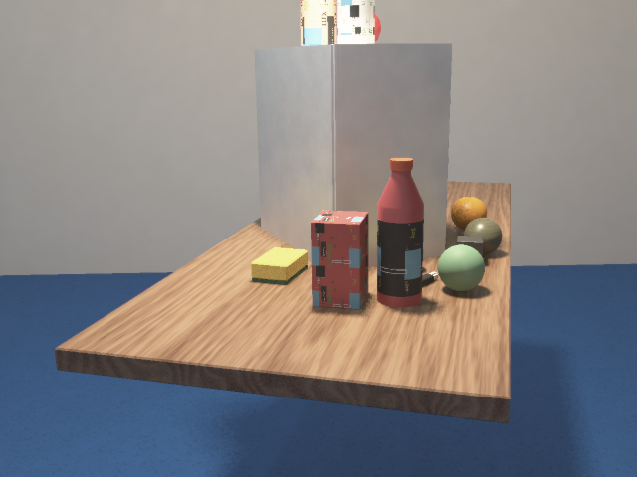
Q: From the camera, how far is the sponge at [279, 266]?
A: 1016 millimeters
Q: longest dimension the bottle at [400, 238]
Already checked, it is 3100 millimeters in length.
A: I think there's been a mix-up: it looks like 200 millimeters, not 3100 millimeters.
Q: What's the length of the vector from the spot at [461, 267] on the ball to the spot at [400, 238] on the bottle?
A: 110 millimeters
